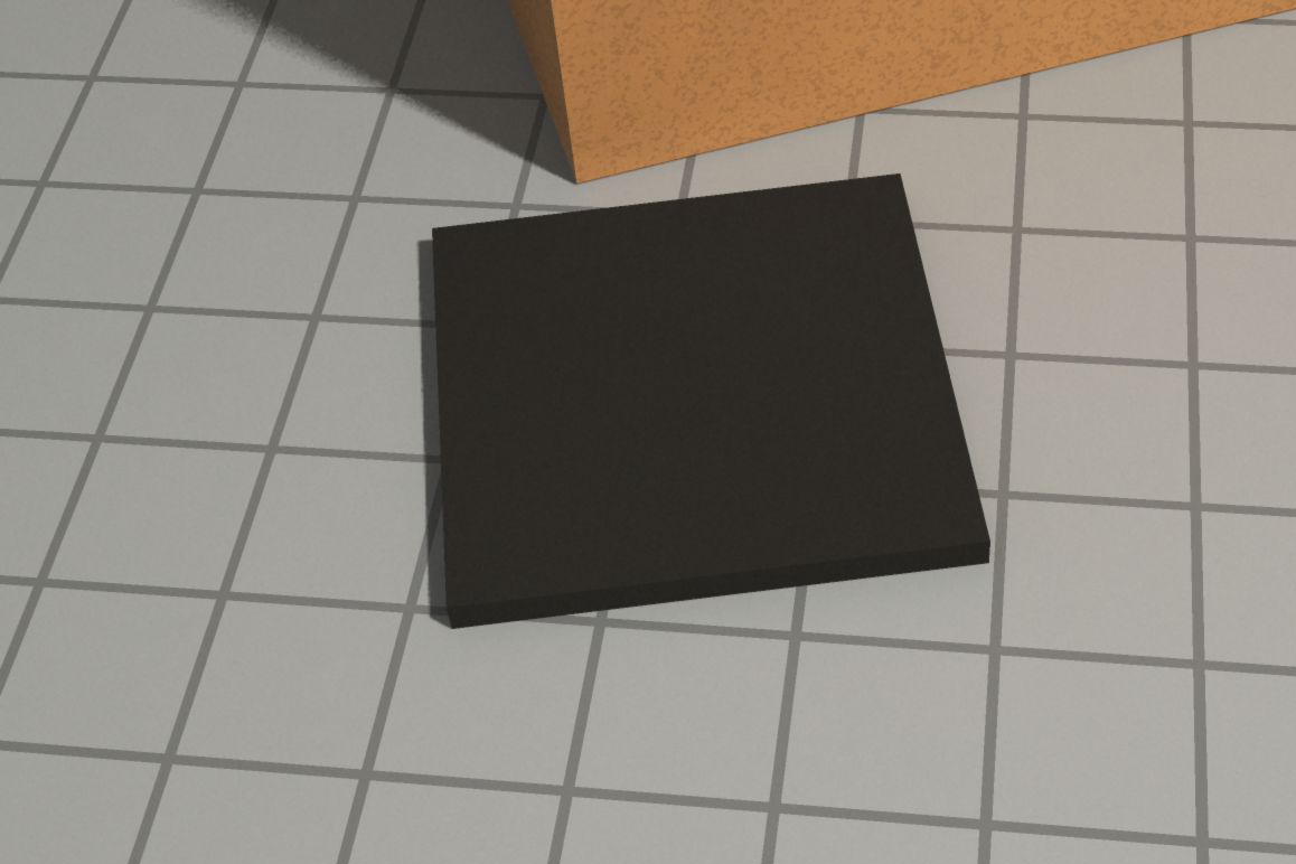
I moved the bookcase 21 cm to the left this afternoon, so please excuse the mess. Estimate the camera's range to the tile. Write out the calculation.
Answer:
Real size ~ 10.6 cm
Opposite edges: (440, 428), (947, 366)
Size in the image = sqrt((947 - 440)**2 + (428 - 366)**2) = 511 px
Focal length ~ 2180 px
Distance from the camera = focal length * real size / size in the image = 2180 * 10.6 / 511 = 45.2 cm
